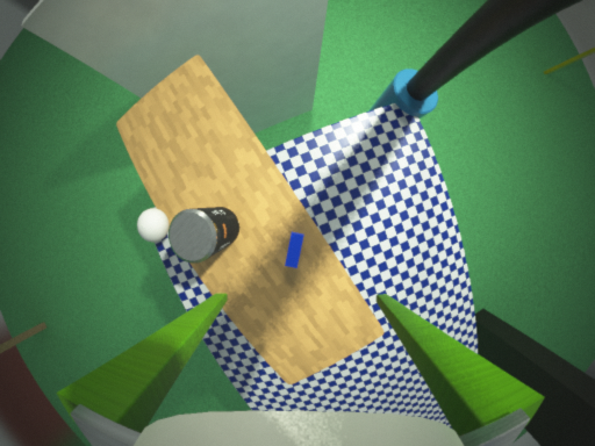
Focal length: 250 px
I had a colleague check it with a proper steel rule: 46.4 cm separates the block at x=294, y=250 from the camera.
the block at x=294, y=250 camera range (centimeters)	46.4
